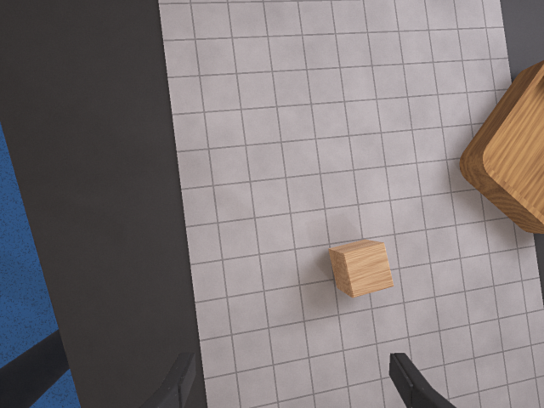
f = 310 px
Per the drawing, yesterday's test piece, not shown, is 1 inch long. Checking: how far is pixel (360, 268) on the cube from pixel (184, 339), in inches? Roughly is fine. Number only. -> 7
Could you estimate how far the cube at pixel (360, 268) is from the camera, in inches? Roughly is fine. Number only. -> 10
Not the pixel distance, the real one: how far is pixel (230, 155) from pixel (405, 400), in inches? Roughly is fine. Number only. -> 9
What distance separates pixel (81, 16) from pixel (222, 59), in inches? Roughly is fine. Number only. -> 5
